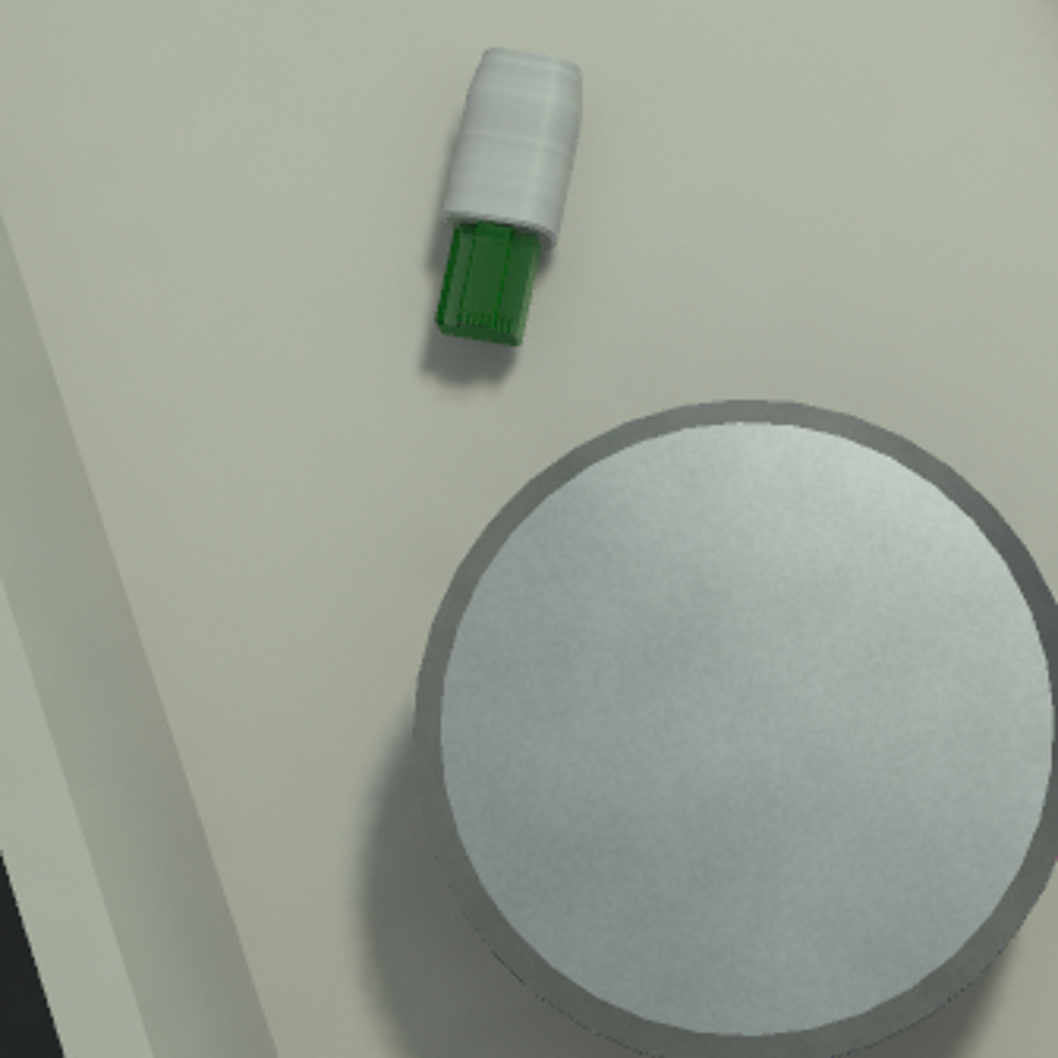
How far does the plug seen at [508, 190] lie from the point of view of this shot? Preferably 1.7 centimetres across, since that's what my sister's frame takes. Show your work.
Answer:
Physical size ≈ 1.6 cm
Edges: (447, 184), (562, 207)
Apparent size = √((562 − 447)² + (207 − 184)²) = 117 px
Focal length ≈ 2730 px
Distance from the camera = focal length × physical size / apparent size = 2730 × 1.6 / 117 = 37.3 cm
